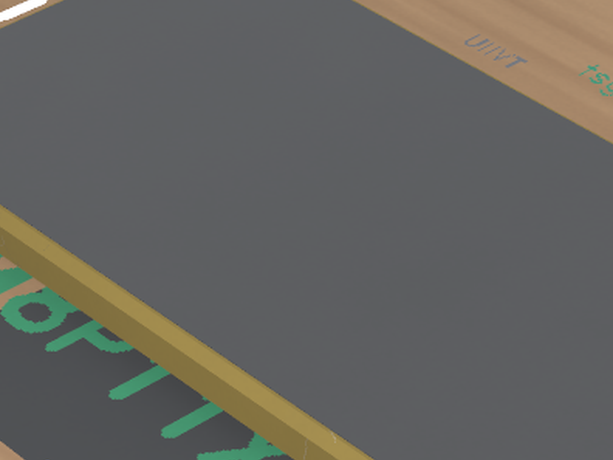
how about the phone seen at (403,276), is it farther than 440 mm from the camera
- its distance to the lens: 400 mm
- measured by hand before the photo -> No.
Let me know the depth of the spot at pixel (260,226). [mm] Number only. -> 410
